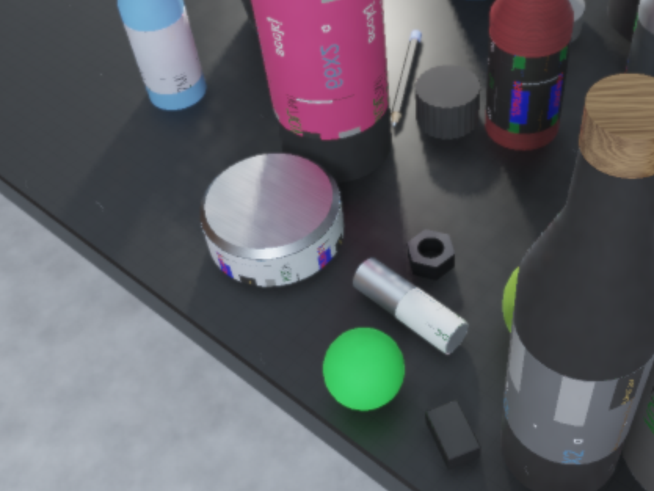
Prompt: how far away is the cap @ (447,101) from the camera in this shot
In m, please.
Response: ~0.566 m.

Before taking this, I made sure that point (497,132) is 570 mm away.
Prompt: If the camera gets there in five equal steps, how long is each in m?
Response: 0.114 m.

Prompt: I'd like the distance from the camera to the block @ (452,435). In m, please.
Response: ~0.434 m.

